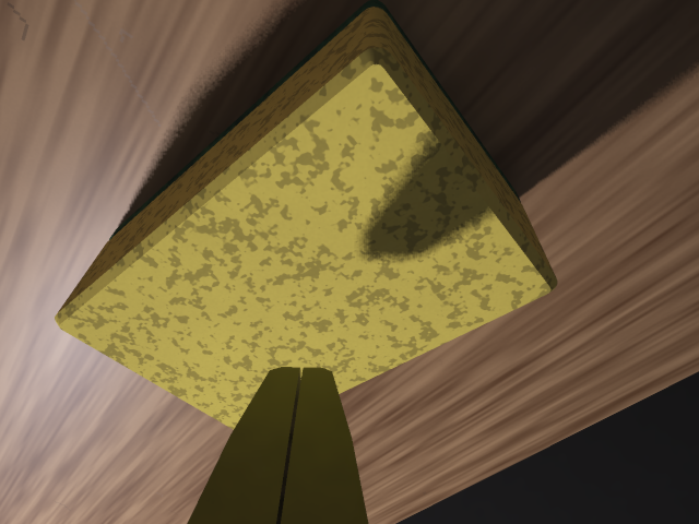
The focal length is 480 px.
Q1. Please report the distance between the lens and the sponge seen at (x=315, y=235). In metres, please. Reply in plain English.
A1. The camera sees the sponge seen at (x=315, y=235) at a depth of 0.099 m.

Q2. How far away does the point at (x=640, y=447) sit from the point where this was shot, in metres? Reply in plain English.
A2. Relative to the camera, the point at (x=640, y=447) sits at a depth of 0.333 m.

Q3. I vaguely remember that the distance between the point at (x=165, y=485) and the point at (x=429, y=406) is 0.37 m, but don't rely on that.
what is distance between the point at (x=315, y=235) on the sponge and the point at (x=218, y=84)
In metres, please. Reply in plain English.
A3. The direct distance between the point at (x=315, y=235) on the sponge and the point at (x=218, y=84) works out to 0.051 m.

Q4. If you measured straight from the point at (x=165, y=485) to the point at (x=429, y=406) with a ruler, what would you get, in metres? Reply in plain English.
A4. Measured in 3D, the distance from the point at (x=165, y=485) to the point at (x=429, y=406) is 0.155 m.

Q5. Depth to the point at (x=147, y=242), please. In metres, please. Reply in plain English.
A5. The z-distance from the camera to the point at (x=147, y=242) is 0.103 m.

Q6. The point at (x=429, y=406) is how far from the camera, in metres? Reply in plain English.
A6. The point at (x=429, y=406) is at a depth of 0.204 m.

